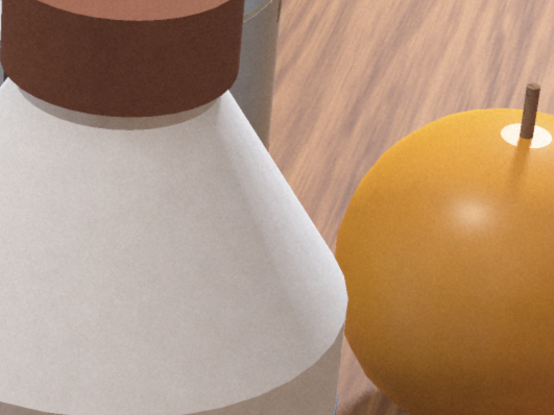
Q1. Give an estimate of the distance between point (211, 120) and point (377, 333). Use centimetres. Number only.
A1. 16

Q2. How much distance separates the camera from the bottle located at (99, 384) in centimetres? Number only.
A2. 33

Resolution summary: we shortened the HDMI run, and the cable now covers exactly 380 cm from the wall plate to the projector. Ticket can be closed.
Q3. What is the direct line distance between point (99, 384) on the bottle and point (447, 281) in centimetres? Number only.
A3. 16

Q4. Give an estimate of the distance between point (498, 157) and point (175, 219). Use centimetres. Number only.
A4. 17

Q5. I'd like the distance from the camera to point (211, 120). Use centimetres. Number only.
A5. 34

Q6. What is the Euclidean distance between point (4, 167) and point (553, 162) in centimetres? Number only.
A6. 18

